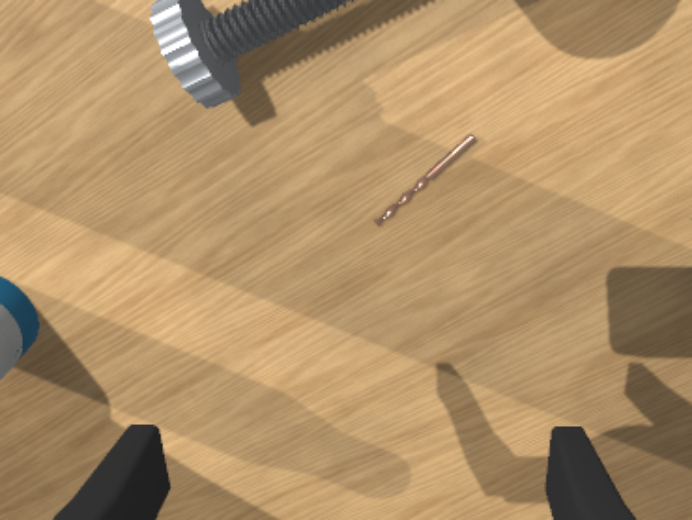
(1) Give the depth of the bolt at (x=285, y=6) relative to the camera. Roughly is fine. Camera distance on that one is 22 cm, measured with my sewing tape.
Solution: 22 cm
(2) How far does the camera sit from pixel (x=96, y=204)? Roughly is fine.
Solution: 28 cm
